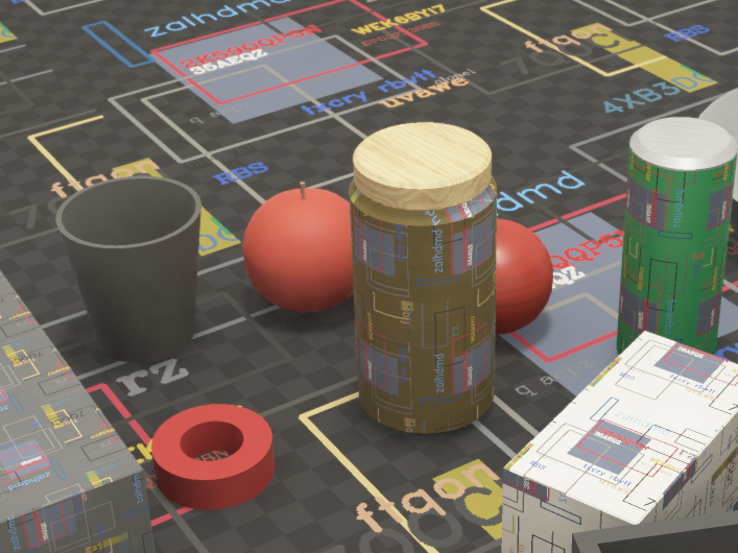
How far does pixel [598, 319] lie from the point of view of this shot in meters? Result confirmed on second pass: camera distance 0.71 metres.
0.71 metres
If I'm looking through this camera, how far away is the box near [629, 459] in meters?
0.531 metres
